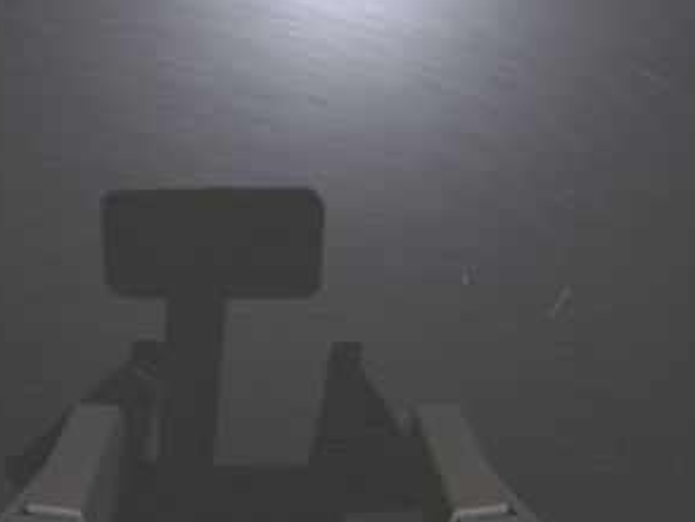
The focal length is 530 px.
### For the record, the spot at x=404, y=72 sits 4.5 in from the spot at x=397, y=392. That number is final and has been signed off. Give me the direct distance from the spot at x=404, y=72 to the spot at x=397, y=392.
4.5 in

